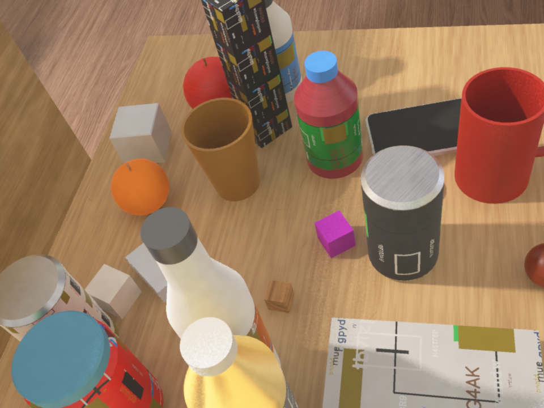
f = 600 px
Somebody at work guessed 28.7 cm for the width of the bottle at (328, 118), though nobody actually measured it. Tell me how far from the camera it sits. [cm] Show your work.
Actual size ≈ 6.0 cm
Edge pixels: (297, 117), (358, 111)
Size in pixels = √((358 - 297)² + (117 - 111)²) = 61 px
Distance = focal length · actual size / size in pixels = 600 · 6.0 / 61 = 59.0 cm
